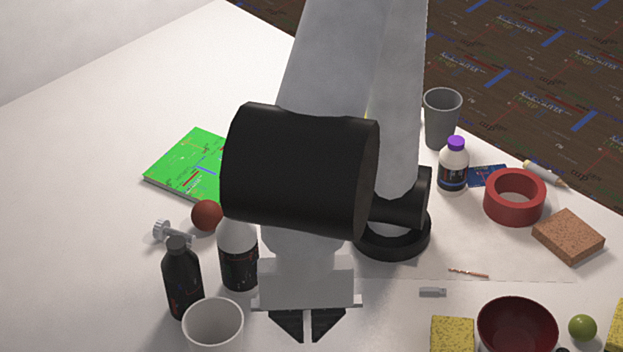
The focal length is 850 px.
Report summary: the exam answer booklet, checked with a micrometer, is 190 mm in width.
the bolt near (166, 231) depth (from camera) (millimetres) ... 1458
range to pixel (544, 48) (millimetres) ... 3394
